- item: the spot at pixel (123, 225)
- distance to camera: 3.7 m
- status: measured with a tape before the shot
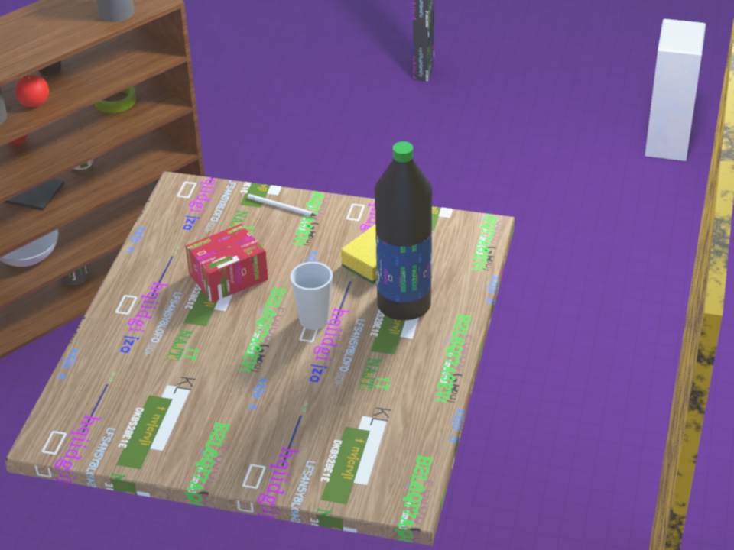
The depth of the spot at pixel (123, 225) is 3.7 m.
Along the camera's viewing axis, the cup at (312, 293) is 2.4 m out.
